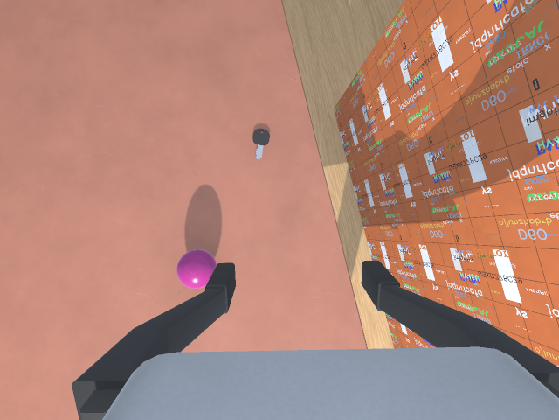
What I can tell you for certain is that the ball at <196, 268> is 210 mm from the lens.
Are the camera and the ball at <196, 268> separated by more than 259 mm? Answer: No.
